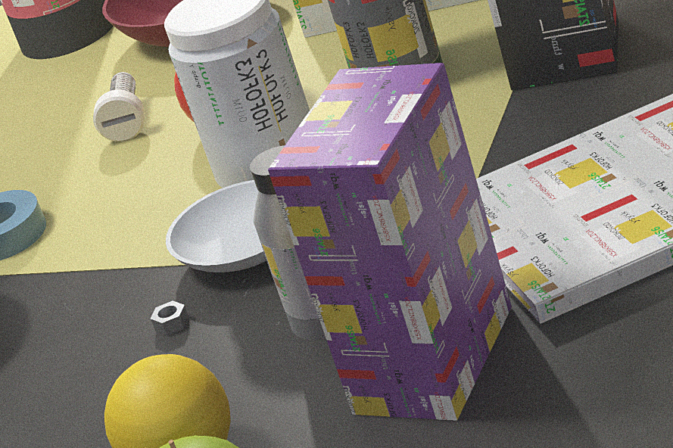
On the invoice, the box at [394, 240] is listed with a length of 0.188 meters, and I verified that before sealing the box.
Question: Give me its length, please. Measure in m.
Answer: 0.188 meters

